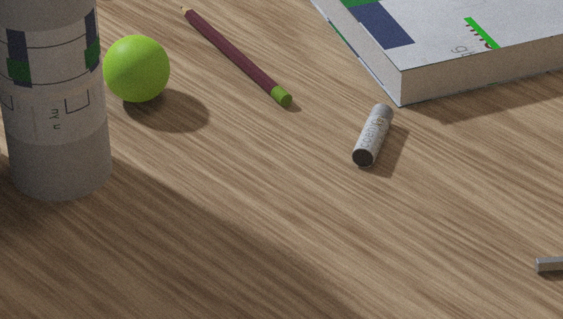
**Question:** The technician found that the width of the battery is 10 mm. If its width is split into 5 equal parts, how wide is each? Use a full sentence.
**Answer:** Going by the figure you gave, it's 2 mm.

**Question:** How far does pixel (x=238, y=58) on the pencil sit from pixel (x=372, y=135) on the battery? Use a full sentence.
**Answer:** Measured in 3D, the distance from pixel (x=372, y=135) on the battery to pixel (x=238, y=58) on the pencil is 95 mm.

